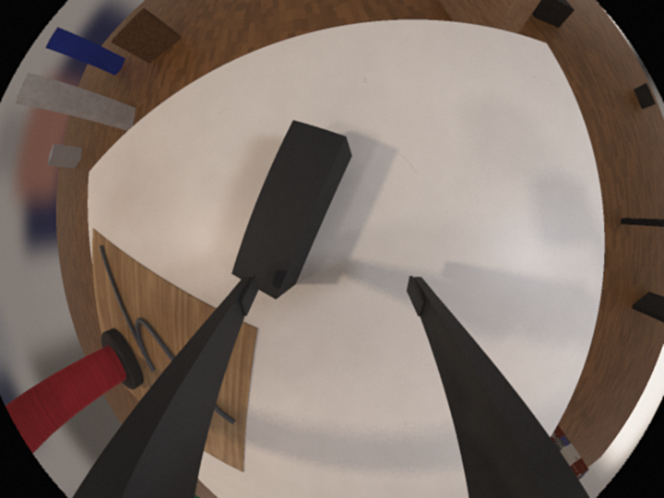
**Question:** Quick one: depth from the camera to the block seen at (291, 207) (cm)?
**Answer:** 10 cm.

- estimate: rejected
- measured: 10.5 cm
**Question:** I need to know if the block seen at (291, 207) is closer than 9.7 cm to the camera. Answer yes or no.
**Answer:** no

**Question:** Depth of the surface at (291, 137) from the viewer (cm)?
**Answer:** The camera is 10.1 cm from the surface at (291, 137).

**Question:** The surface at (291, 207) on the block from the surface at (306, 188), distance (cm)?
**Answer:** Straight line: 1.1 cm.

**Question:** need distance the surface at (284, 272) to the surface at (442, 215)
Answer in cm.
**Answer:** It comes to 9.5 cm.

